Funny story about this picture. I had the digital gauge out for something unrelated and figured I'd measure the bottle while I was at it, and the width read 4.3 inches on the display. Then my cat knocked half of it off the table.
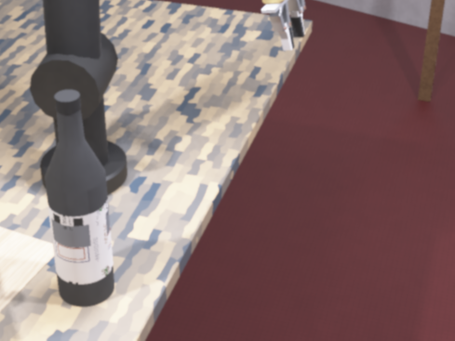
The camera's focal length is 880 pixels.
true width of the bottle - 4.3 inches
